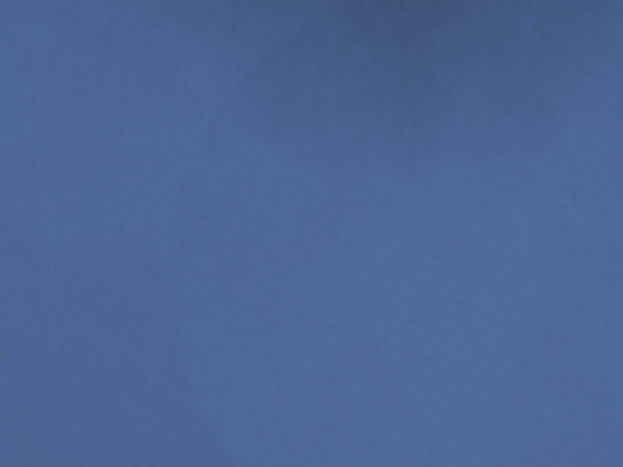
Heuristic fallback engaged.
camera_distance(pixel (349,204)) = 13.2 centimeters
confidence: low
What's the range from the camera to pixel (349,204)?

20.7 centimeters

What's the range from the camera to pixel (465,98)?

19.8 centimeters

